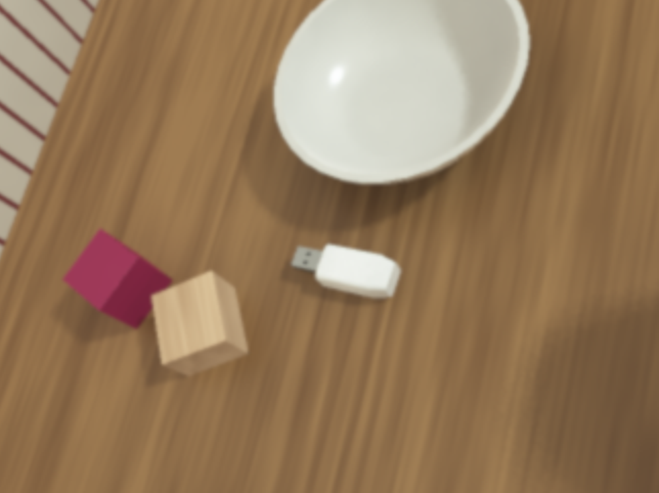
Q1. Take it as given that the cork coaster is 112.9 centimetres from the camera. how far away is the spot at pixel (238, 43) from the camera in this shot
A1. 32.1 centimetres

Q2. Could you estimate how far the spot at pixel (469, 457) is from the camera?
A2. 21 centimetres

